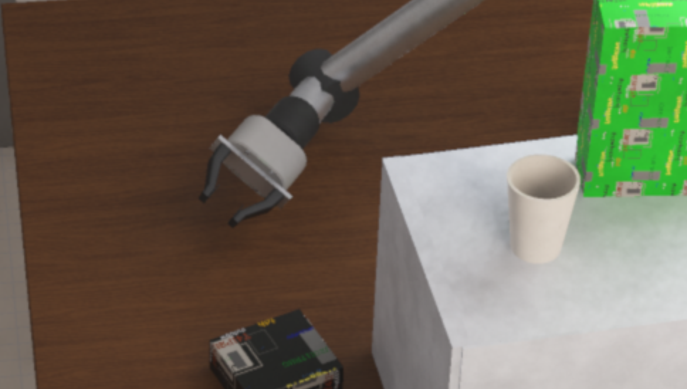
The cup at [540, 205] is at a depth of 7.7 ft.
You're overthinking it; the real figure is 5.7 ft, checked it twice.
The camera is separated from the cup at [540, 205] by 5.7 ft.
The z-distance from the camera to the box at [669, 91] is 5.8 ft.
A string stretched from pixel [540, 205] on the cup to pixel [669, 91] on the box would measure 0.4 ft.
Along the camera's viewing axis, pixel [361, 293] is 6.7 ft out.
